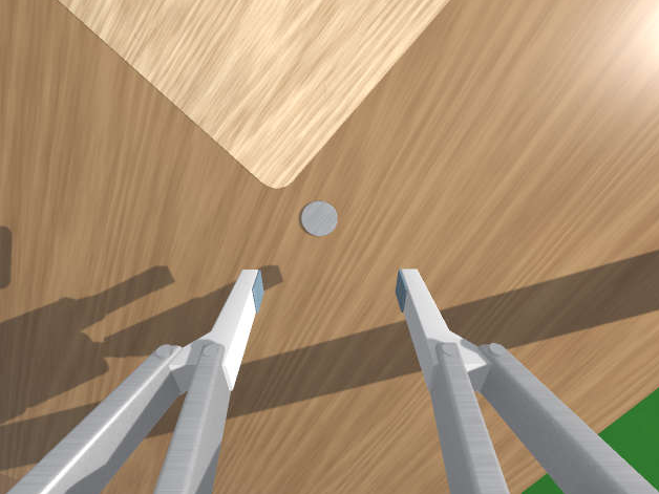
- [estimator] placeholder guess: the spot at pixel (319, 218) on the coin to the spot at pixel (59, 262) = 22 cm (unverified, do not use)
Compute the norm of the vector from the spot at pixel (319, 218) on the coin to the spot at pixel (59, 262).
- About 20.1 cm.
